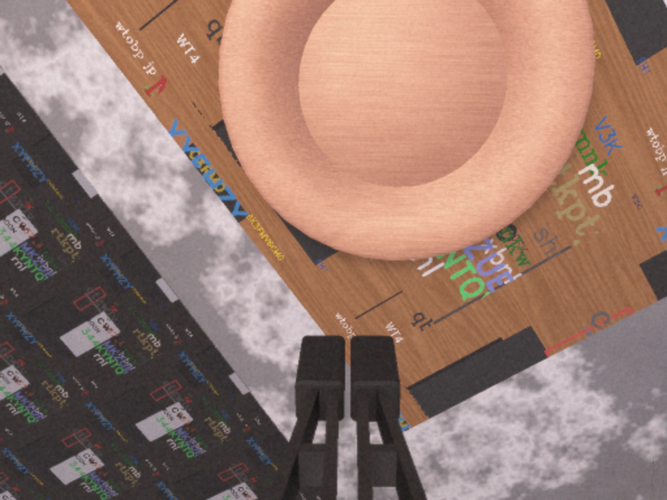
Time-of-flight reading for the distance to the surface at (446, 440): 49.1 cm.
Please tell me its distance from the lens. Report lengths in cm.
49.1 cm
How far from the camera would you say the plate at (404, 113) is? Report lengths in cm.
38.6 cm
